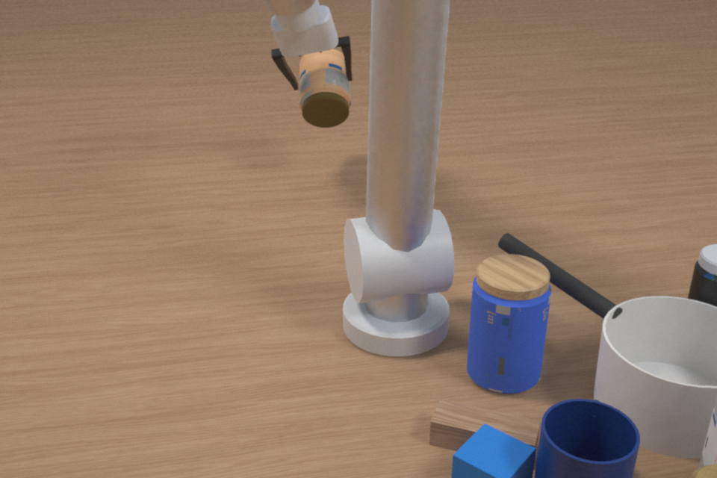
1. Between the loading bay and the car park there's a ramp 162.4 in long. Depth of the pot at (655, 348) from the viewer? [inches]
39 in
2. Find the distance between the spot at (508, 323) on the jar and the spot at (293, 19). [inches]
22.6 in
